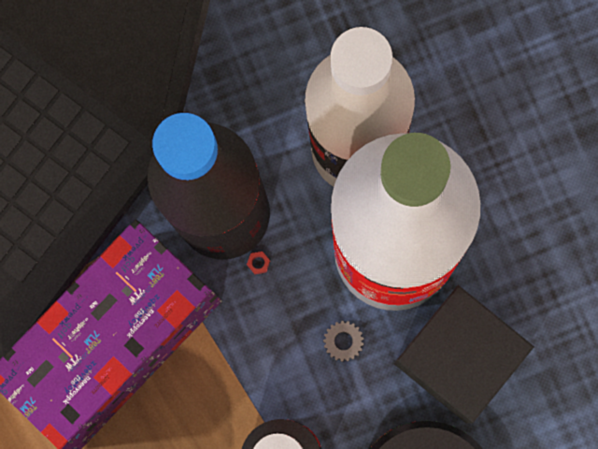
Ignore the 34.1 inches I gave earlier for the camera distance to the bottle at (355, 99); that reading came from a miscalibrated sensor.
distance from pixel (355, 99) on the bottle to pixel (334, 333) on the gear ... 8.7 inches
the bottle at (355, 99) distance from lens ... 29.4 inches
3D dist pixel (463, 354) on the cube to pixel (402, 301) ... 1.9 inches
